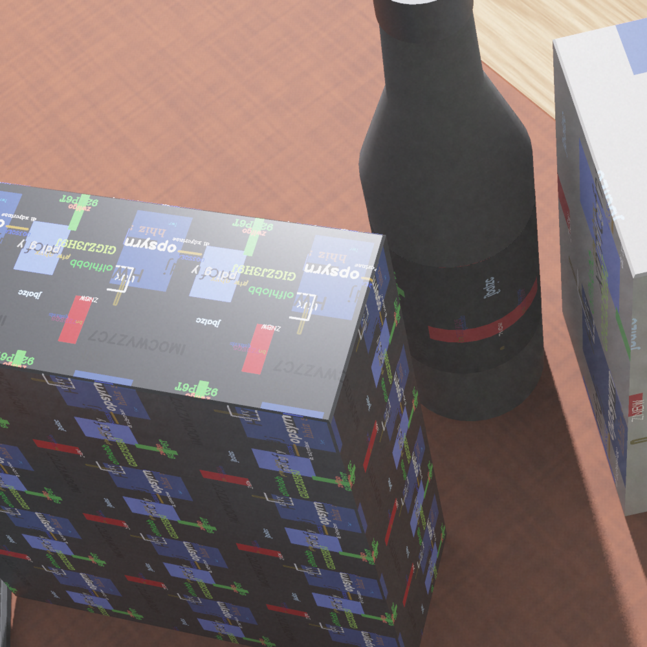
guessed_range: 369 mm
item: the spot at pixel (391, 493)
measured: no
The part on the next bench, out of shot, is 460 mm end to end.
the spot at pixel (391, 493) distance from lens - 495 mm
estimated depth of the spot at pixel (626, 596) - 586 mm
